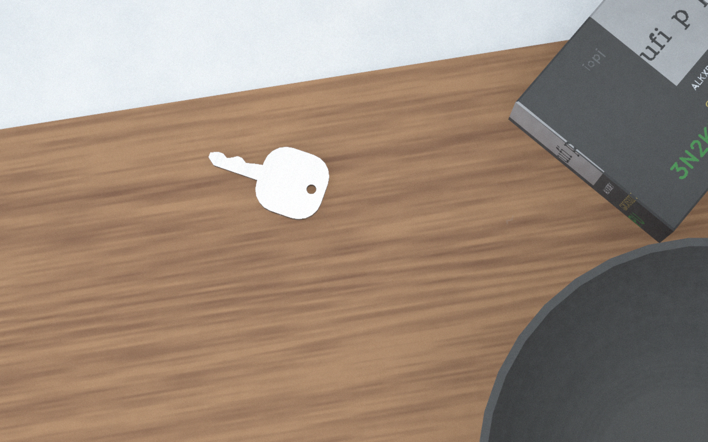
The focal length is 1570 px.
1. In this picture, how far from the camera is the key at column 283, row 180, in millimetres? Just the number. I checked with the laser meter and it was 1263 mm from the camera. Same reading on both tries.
1263
